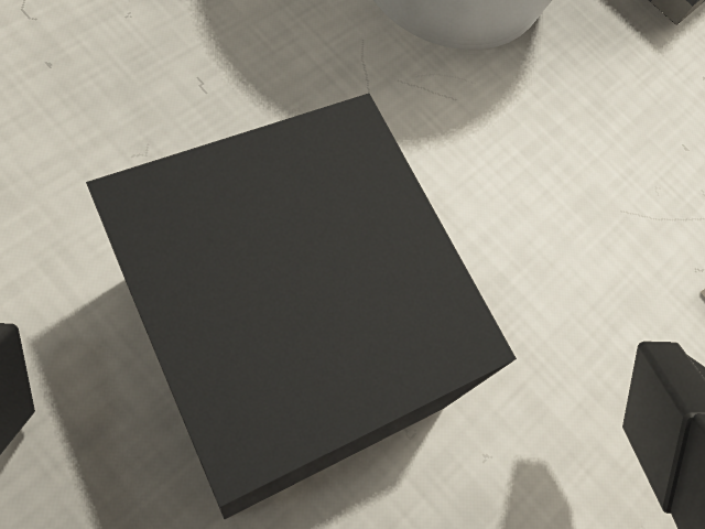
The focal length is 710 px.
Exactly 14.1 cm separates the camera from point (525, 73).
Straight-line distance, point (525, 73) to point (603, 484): 8 cm.
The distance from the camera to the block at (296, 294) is 8.2 cm.
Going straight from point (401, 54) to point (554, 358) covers 6.5 cm.
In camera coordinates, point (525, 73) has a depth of 14.1 cm.
